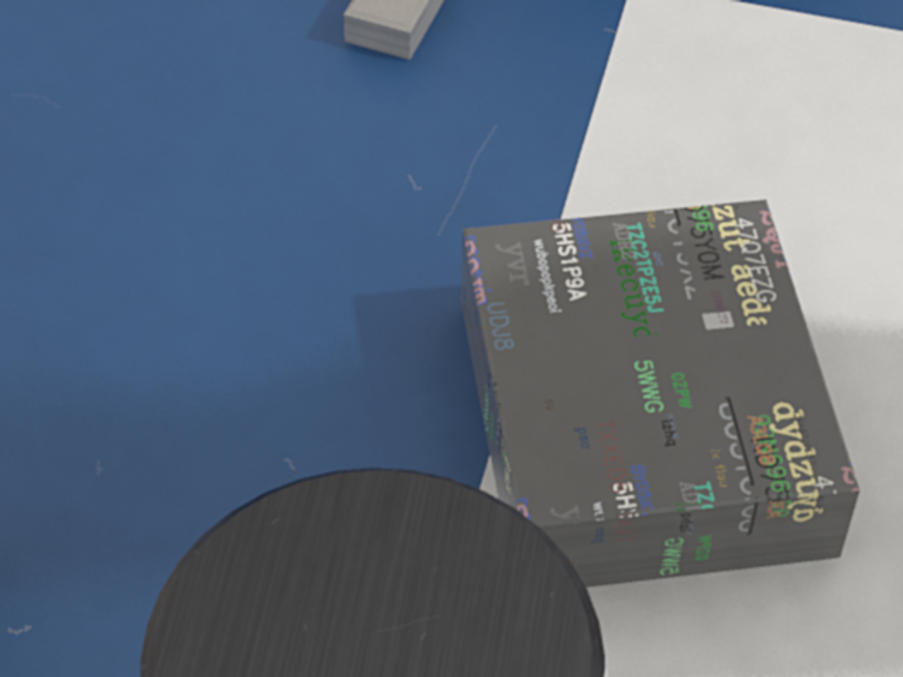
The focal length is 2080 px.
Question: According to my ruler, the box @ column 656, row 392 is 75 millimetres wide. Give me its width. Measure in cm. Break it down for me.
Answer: Real size ≈ 7.5 cm (from the question)
So the width is 7.5 cm.
